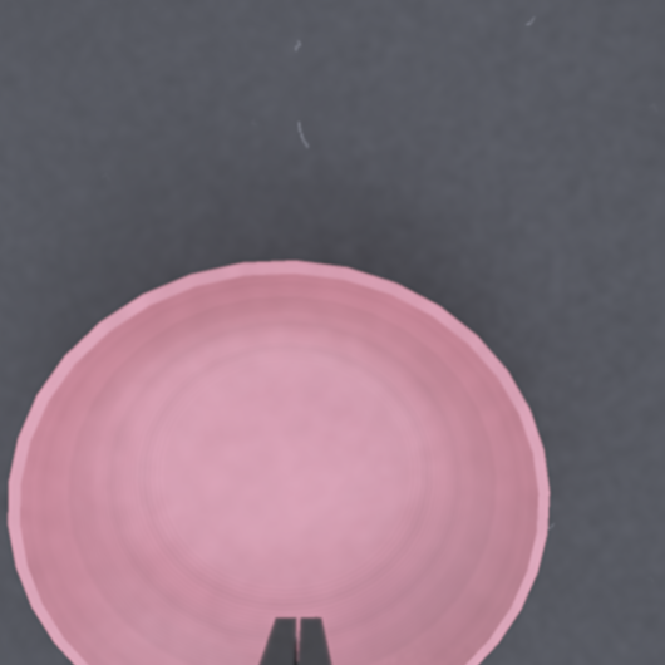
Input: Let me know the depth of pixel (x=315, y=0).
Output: 15.4 cm
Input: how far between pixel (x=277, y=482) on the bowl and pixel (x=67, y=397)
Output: 6.9 cm
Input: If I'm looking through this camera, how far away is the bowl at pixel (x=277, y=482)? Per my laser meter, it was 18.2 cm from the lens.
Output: 18.2 cm
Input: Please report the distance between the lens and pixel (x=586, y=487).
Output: 19.3 cm
